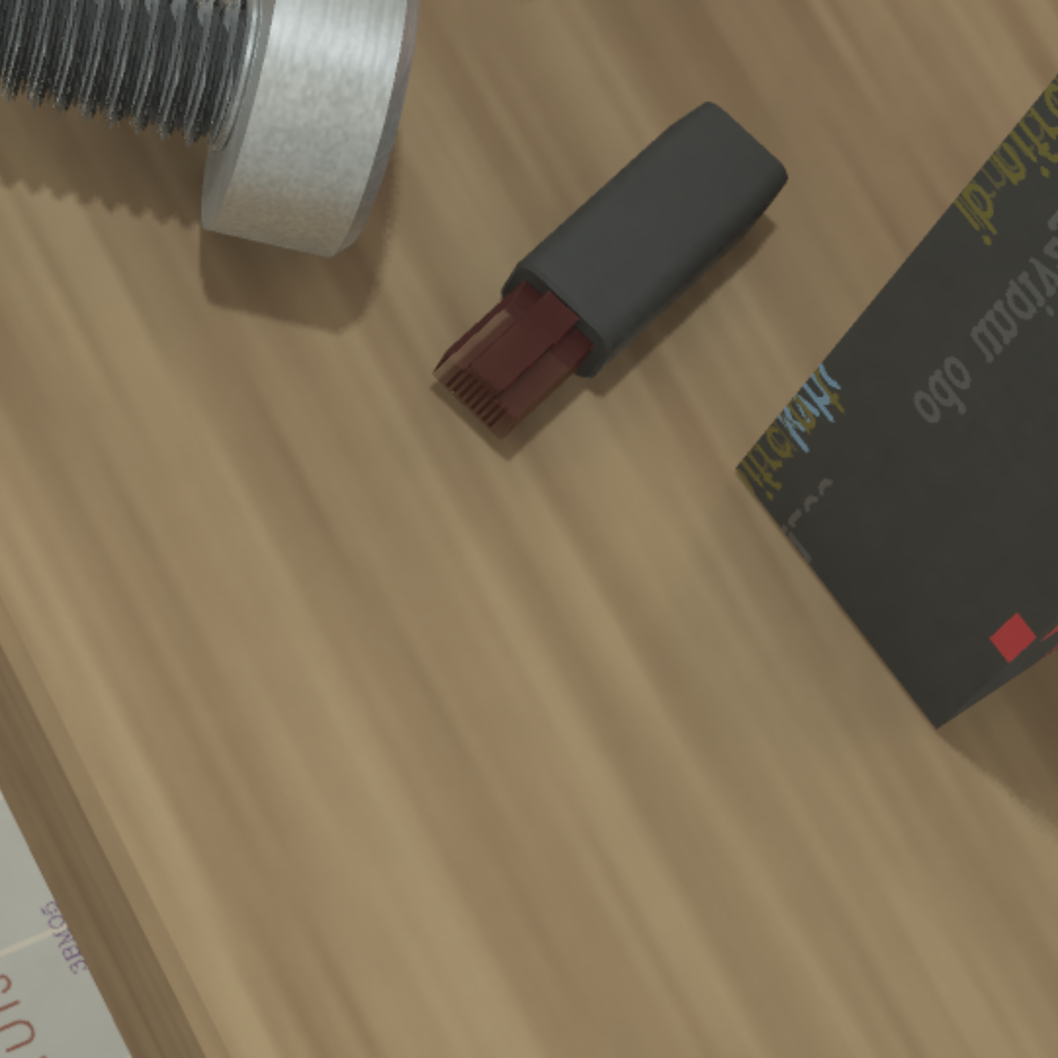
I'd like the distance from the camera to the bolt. 49.1 centimetres
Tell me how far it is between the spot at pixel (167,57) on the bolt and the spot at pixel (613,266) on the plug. 6.1 centimetres
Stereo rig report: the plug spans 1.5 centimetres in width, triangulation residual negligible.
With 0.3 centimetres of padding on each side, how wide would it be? 2.1 centimetres
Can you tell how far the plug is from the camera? 47.2 centimetres
